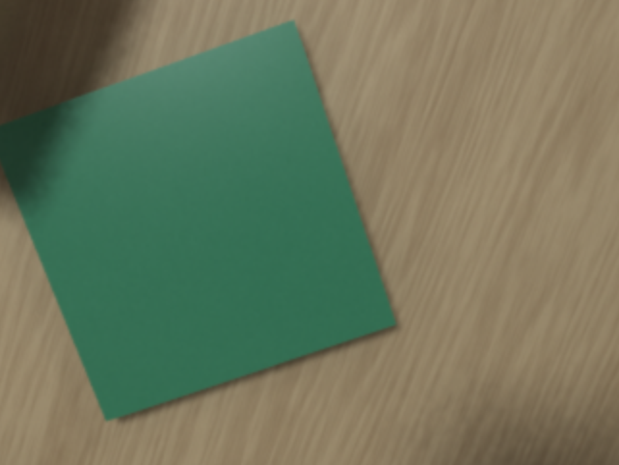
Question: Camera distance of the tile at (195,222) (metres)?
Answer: ~0.24 m

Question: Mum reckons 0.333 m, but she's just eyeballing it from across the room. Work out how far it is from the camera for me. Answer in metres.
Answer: ~0.24 m

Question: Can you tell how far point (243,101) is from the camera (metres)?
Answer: ~0.235 m

